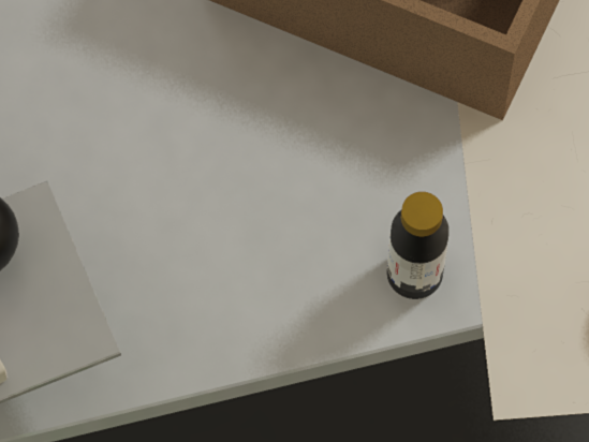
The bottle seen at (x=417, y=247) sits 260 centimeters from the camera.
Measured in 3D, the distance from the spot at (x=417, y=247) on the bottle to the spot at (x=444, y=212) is 15 centimeters.
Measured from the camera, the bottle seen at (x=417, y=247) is 260 centimeters away.
